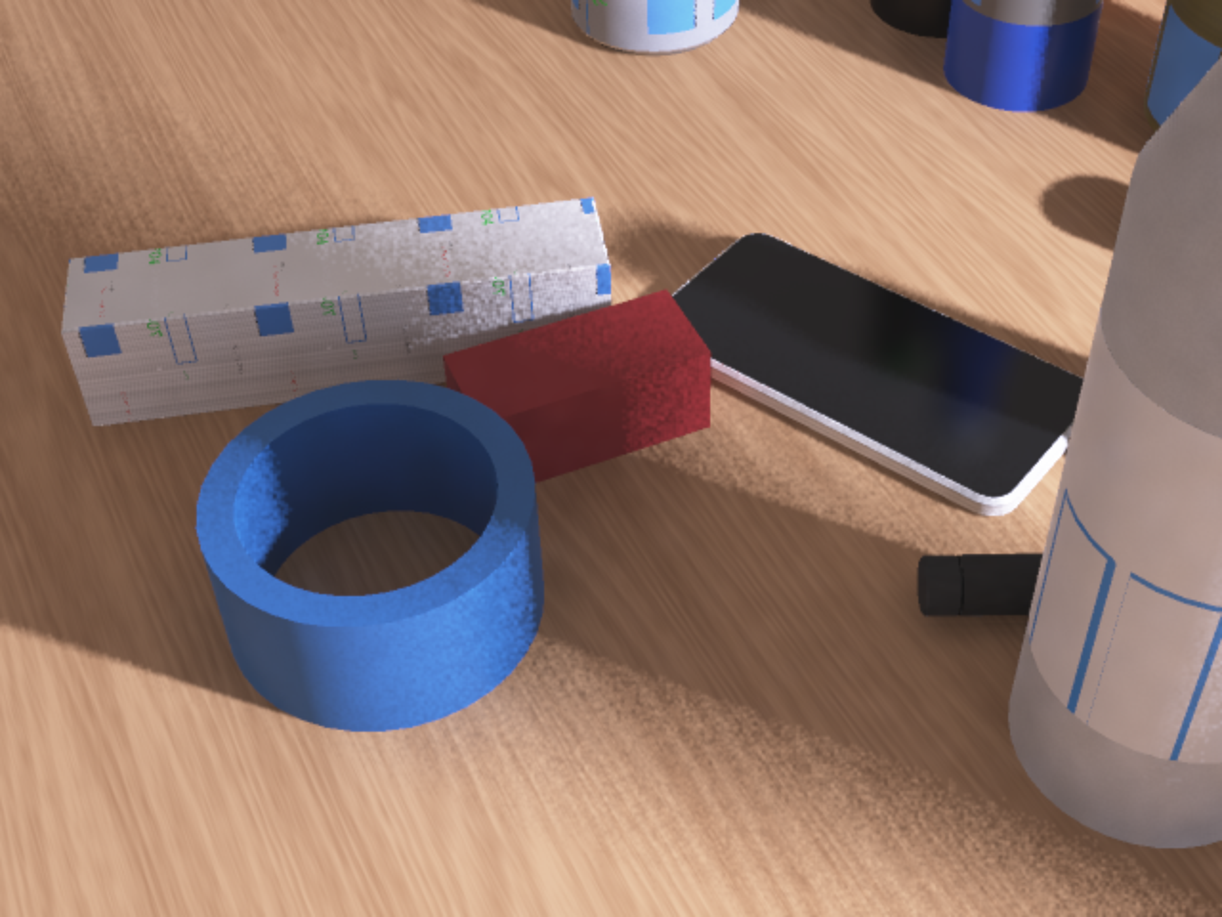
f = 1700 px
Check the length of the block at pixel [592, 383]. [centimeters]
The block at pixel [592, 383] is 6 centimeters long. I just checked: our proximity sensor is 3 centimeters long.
It's 6 centimeters.

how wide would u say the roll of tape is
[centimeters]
8 centimeters wide.

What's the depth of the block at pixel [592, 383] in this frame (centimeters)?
It's 46 centimeters away.

